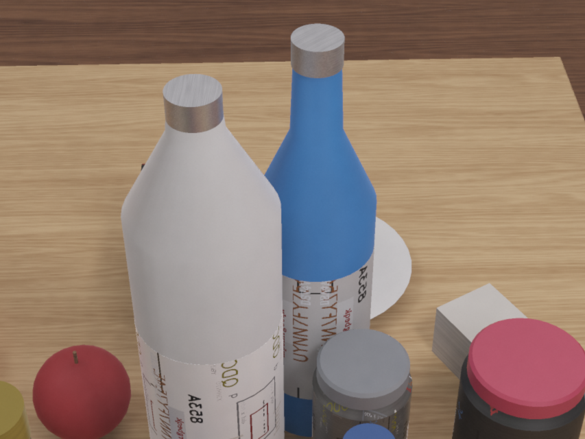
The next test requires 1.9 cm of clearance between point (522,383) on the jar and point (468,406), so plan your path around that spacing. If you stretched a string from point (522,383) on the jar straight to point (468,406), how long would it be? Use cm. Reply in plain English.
Measured point to point, point (522,383) on the jar and point (468,406) are 3.9 cm apart.
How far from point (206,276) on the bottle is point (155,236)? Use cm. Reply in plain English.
A string stretched from point (206,276) on the bottle to point (155,236) would measure 3.4 cm.
